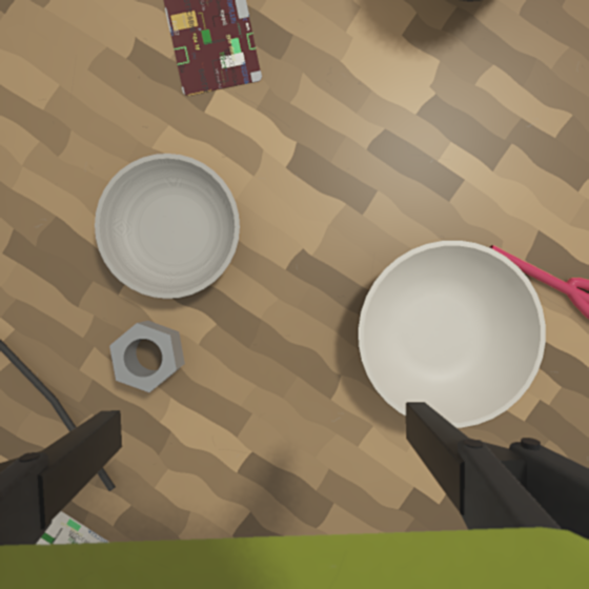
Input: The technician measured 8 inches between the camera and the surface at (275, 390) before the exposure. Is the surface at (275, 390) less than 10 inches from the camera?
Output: Yes.
